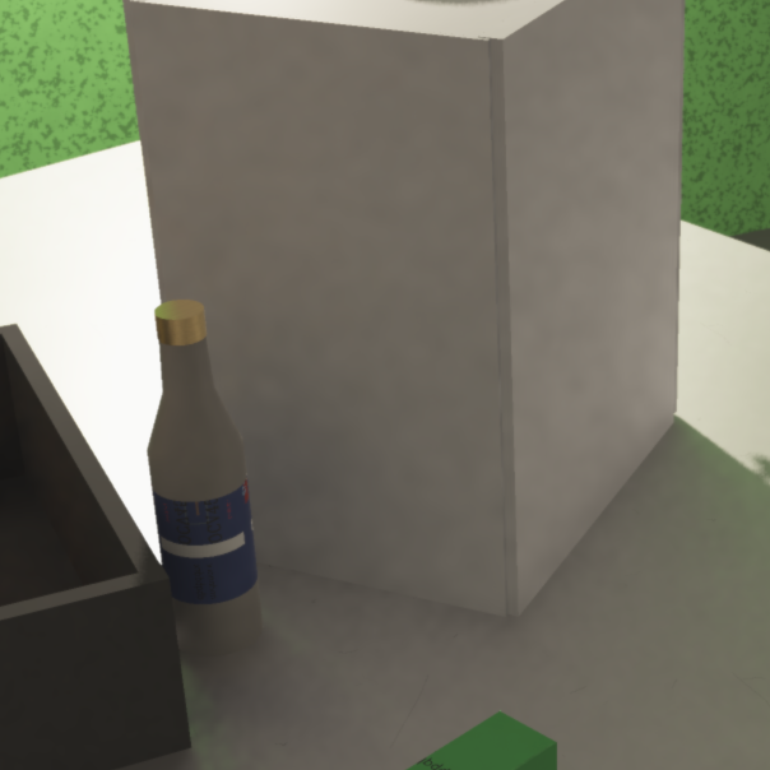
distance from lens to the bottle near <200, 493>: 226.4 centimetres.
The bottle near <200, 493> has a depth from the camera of 226.4 centimetres.
